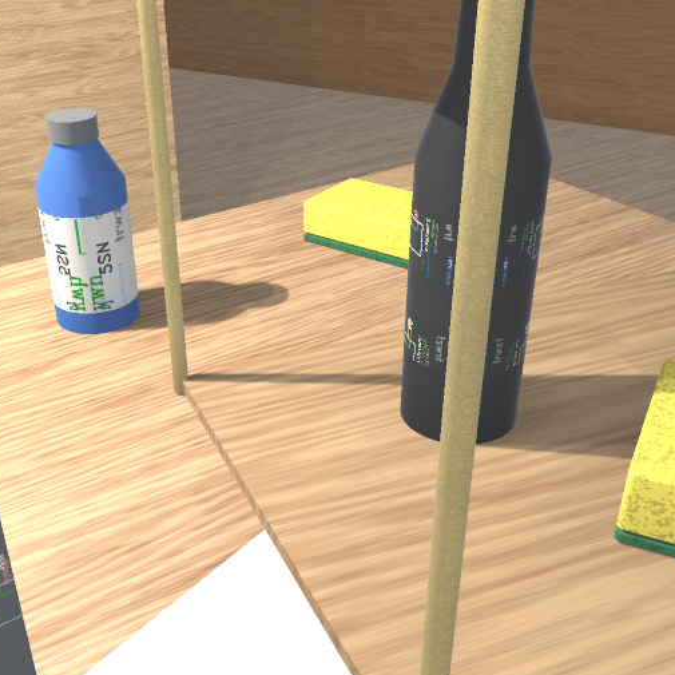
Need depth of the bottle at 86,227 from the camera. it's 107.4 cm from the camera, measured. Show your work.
Distance ≈ 107.4 cm (your figure)
There's nothing to calculate: the depth is 107.4 cm.
